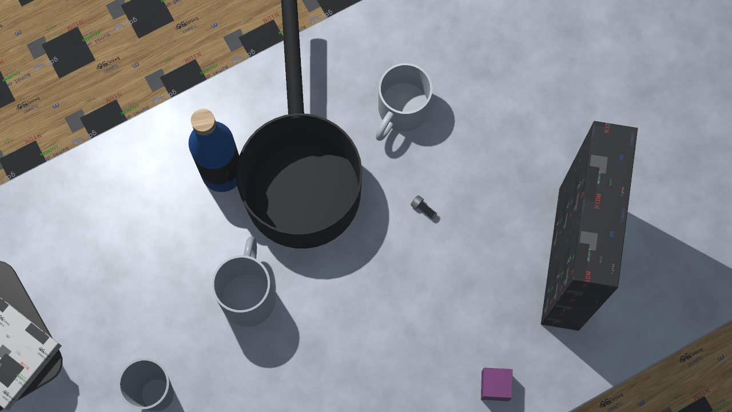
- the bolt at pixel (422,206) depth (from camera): 1.88 m
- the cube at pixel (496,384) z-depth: 1.79 m
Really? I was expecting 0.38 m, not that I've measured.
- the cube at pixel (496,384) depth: 1.79 m
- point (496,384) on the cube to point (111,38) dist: 1.21 m
